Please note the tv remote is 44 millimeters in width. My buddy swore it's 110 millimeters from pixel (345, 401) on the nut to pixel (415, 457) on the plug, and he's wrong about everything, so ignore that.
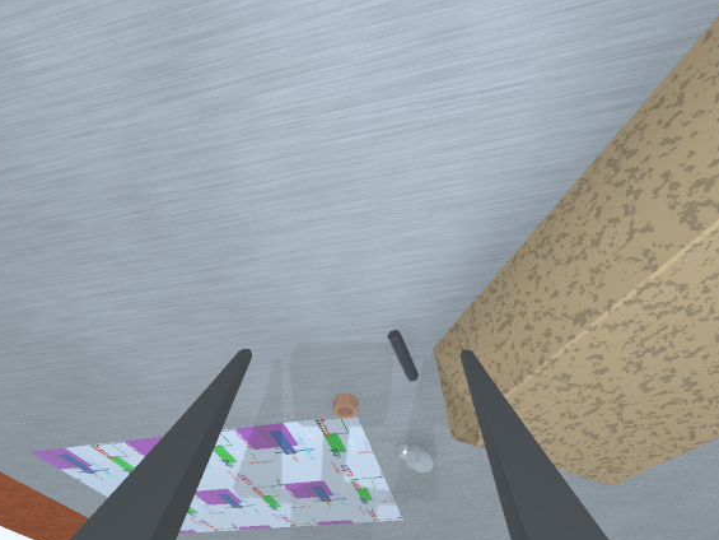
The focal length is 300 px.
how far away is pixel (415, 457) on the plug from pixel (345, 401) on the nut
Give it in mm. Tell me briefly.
Looks like 84 millimeters.
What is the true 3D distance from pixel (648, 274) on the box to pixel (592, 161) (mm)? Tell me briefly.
approx 58 millimeters
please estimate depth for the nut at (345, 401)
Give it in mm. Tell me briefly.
I'd say 196 millimeters.
